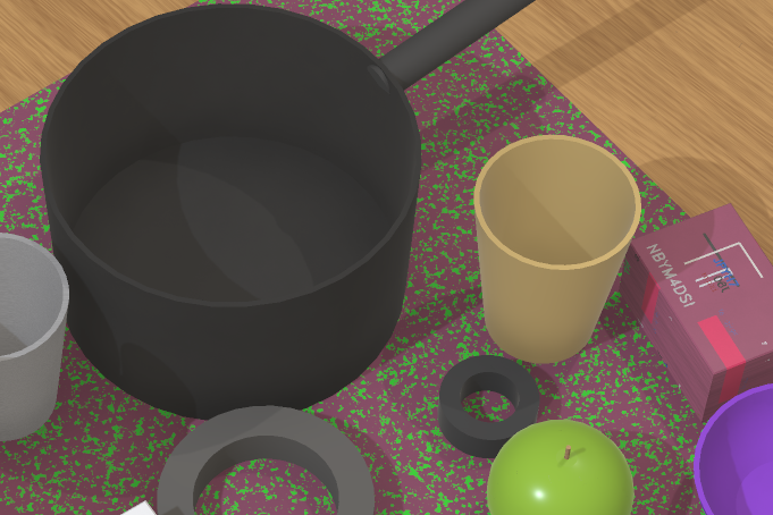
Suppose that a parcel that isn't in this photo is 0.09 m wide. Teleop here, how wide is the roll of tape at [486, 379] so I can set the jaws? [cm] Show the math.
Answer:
Distance from the camera ≈ 146.3 cm
Opposite edges: (445, 437), (524, 369)
Span in the image = sqrt((524 - 445)^2 + (437 - 369)^2) = 104 px
Focal length ≈ 2730 px
Real span = distance from the camera * span in the image / focal length = 146.3 * 104 / 2730 = 5.6 cm
